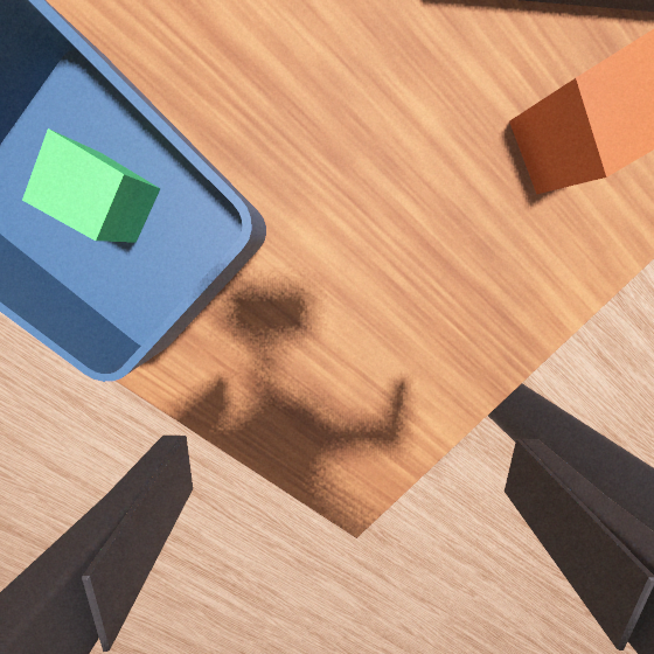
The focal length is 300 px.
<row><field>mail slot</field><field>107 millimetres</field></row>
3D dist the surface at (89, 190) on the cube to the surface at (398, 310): 154 millimetres
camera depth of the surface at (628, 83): 114 millimetres
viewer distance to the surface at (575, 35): 143 millimetres
